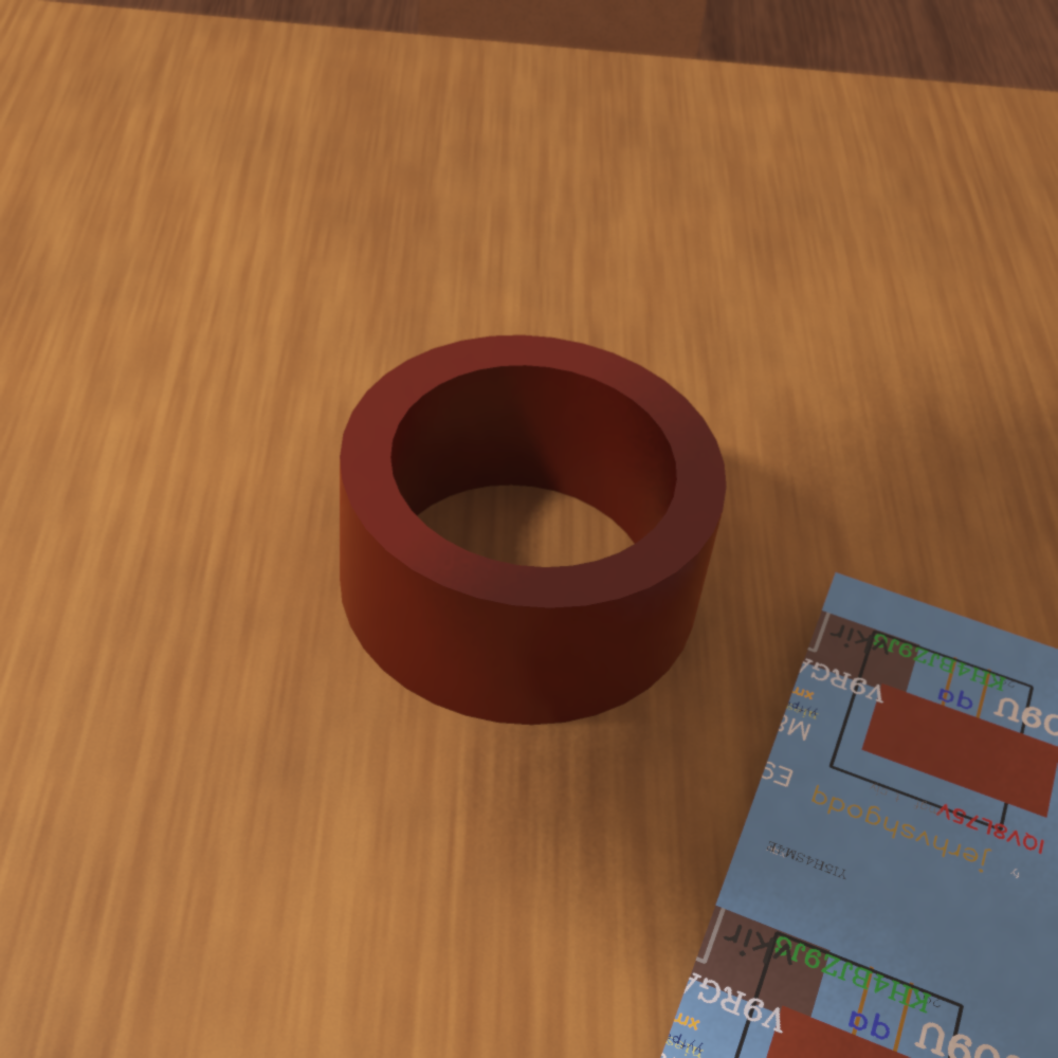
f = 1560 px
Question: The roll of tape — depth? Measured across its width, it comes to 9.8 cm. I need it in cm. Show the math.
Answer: Real size = 9.8 cm (from the question)
Edge pixels: (340, 529), (717, 529)
Size in pixels = 717 - 340 = 377 px
Depth = focal length * real size / size in pixels = 1560 * 9.8 / 377 = 40.6 cm
